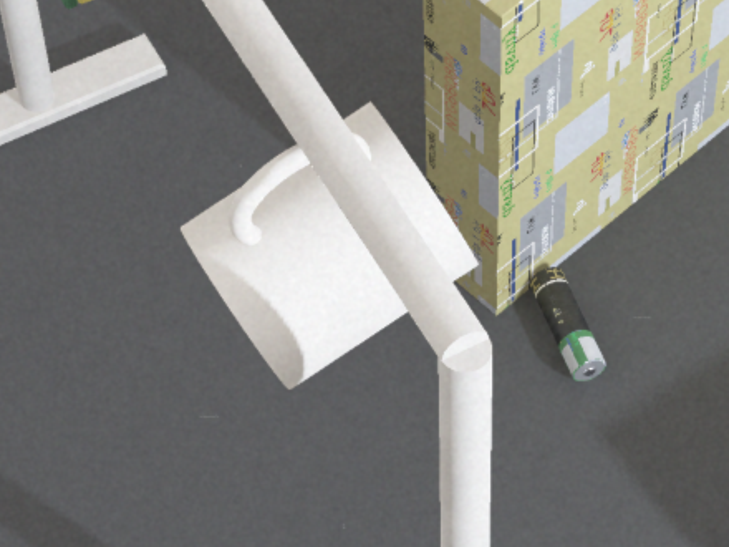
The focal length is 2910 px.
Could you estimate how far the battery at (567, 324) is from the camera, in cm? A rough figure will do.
170 centimeters.
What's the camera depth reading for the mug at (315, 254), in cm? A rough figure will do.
129 centimeters.
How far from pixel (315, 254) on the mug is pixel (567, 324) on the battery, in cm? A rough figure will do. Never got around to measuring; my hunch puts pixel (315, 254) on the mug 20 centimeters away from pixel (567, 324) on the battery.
43 centimeters.
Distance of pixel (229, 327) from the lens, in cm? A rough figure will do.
173 centimeters.
